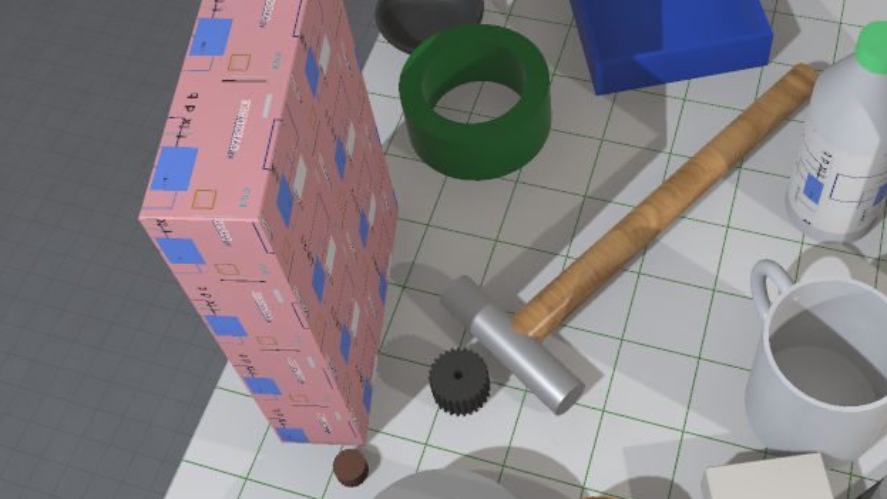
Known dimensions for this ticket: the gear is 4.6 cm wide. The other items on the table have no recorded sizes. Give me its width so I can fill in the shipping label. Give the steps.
True span = 4.6 cm (given)
Answer: 4.6 cm
